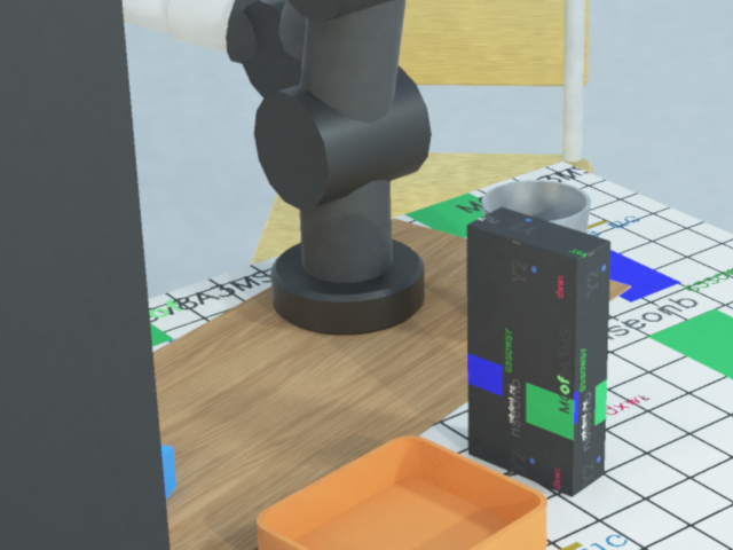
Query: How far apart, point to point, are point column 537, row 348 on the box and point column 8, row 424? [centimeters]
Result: 41 centimetres
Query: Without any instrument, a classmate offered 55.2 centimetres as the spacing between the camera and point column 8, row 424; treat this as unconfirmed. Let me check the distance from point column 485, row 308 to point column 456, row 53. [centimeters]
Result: 146.9 centimetres
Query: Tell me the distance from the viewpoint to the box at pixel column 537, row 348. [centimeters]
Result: 124.2 centimetres
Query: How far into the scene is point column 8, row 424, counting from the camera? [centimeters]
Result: 95.4 centimetres
